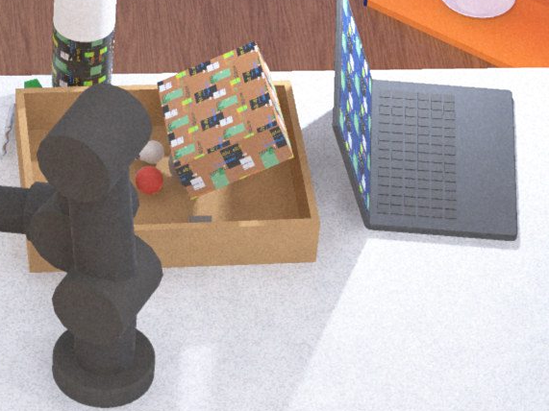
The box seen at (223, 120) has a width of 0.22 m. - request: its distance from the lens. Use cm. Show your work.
Physical size = 22.0 cm (as stated)
Endpoints: (169, 142), (277, 98)
Size in the image = √((277 − 169)² + (142 − 98)²) = 117 px
Focal length ≈ 3120 px
Depth = focal length × physical size ÷ size in the image = 3120 × 22.0 ÷ 117 = 586.7 cm
